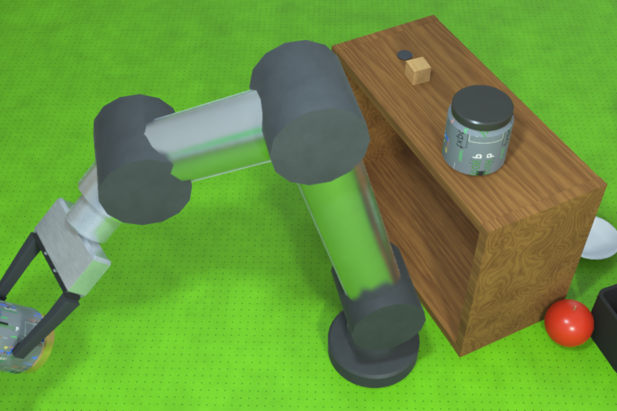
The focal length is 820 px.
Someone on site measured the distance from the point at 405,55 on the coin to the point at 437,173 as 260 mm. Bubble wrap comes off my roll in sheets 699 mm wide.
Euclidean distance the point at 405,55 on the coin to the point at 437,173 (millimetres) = 260
